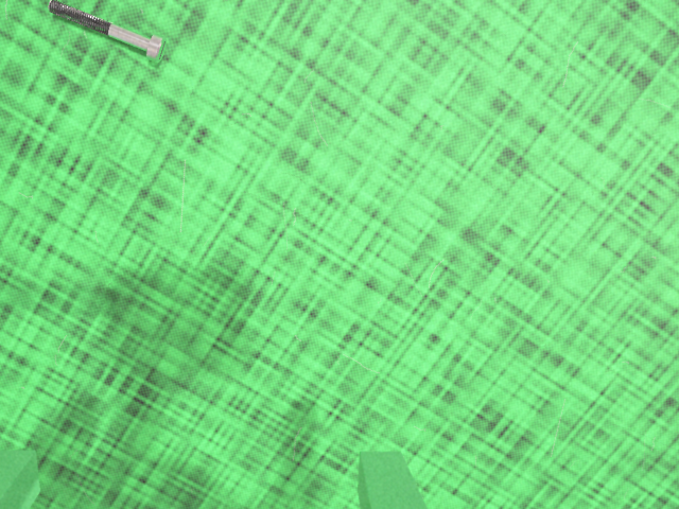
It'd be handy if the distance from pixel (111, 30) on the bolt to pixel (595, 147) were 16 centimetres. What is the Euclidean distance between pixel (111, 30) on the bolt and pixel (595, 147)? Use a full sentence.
The segment joining pixel (111, 30) on the bolt and pixel (595, 147) has a length of 14.8 centimetres.
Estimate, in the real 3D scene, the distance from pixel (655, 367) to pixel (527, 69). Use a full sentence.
The direct distance between pixel (655, 367) and pixel (527, 69) works out to 11.1 centimetres.
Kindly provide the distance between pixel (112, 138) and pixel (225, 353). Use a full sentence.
The Euclidean distance from pixel (112, 138) to pixel (225, 353) measures 7.8 centimetres.
